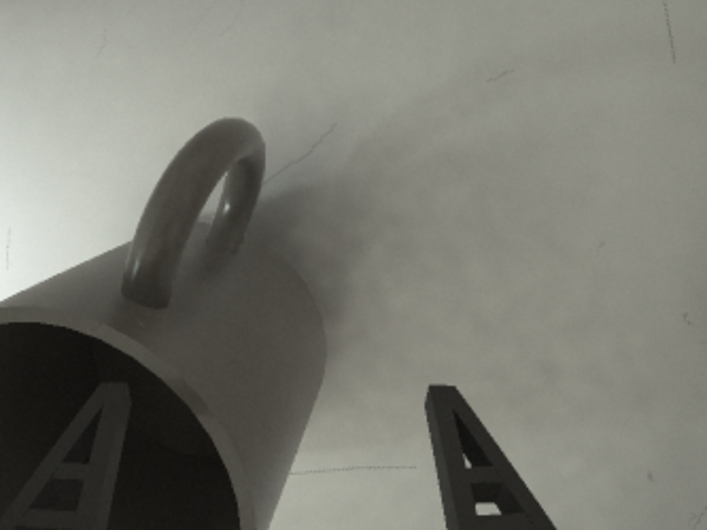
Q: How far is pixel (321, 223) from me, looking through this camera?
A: 20.8 cm.
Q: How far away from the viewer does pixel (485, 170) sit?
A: 20.1 cm.
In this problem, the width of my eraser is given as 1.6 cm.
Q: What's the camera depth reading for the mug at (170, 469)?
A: 21.1 cm.
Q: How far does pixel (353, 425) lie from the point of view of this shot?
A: 22 cm.
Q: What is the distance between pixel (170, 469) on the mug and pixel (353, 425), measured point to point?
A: 6.1 cm.
